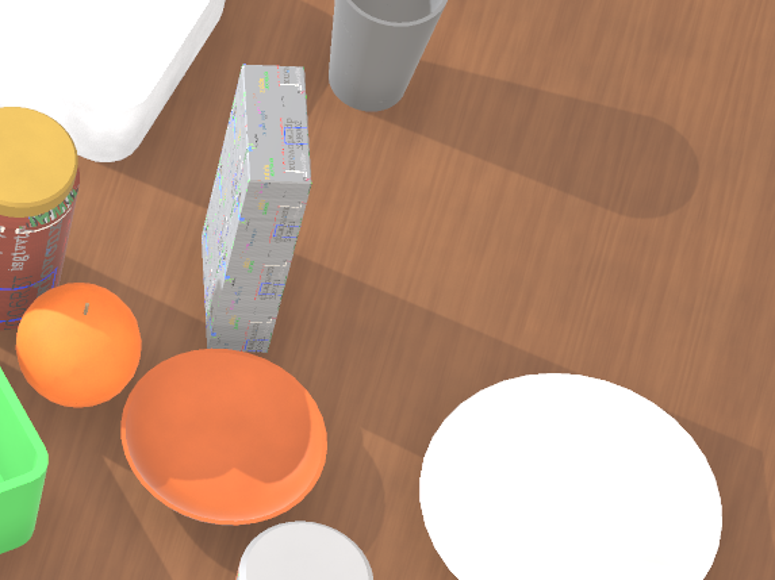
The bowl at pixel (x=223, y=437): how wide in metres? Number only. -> 0.13
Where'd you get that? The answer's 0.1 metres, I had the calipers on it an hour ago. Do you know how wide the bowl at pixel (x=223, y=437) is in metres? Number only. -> 0.1
